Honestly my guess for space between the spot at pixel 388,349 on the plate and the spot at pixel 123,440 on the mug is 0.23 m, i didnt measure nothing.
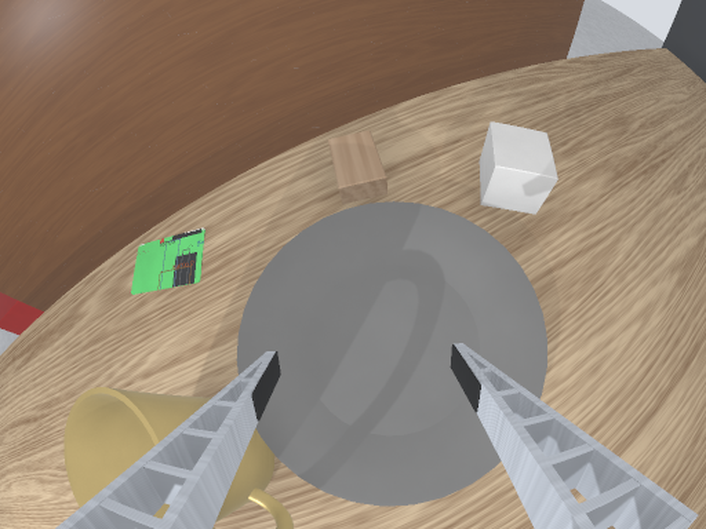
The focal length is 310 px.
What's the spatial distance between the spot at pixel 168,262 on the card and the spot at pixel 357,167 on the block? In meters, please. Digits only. 0.19
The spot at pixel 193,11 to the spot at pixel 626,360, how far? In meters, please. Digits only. 0.66
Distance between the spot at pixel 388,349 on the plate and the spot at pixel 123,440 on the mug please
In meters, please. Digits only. 0.18
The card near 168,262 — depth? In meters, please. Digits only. 0.25
